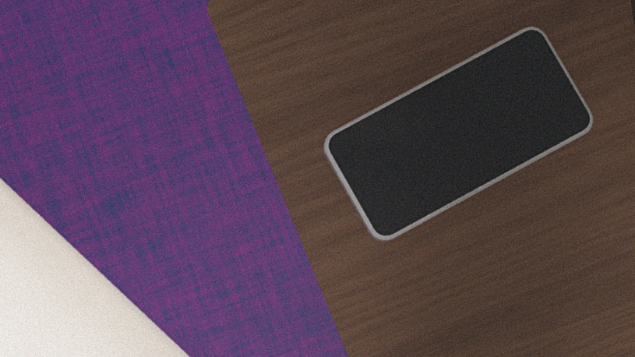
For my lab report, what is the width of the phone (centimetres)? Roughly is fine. around 7 cm
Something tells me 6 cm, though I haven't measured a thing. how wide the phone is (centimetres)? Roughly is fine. around 7 cm
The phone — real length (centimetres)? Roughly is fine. around 14 cm
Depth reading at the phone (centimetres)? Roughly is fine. around 97 cm
